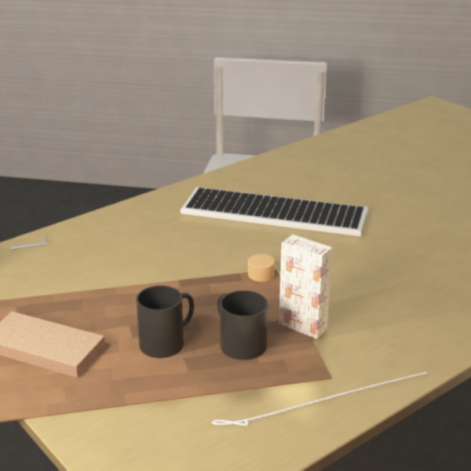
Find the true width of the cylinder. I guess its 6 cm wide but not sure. 5 cm
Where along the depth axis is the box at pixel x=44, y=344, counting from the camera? I'd estimate 156 cm.
